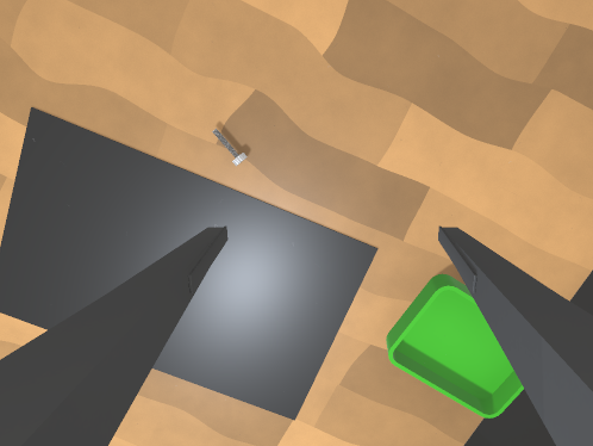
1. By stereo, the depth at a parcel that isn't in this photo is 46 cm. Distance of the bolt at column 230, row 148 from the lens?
The camera sees the bolt at column 230, row 148 at a depth of 32.6 cm.
